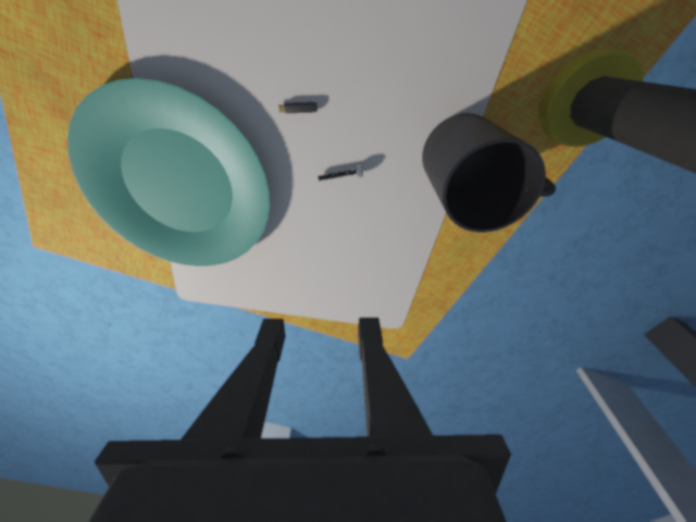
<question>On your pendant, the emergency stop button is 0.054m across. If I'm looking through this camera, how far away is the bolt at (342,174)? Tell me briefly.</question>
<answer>0.379m, roughly.</answer>
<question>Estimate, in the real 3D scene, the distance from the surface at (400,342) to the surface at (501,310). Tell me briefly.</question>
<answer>Roughly 1.278m.</answer>
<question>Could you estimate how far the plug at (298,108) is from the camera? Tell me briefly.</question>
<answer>Looks like 0.34m.</answer>
